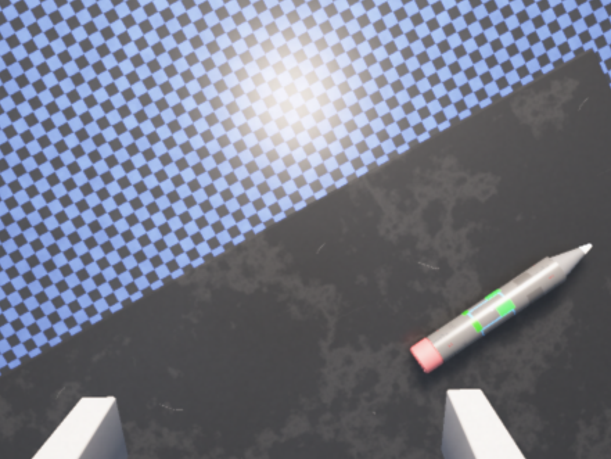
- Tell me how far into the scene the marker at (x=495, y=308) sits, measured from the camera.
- about 0.279 metres
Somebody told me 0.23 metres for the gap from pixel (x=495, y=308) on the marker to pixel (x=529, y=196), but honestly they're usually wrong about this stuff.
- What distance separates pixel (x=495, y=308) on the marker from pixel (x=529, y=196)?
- about 0.078 metres
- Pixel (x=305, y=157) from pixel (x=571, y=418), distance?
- about 0.923 metres
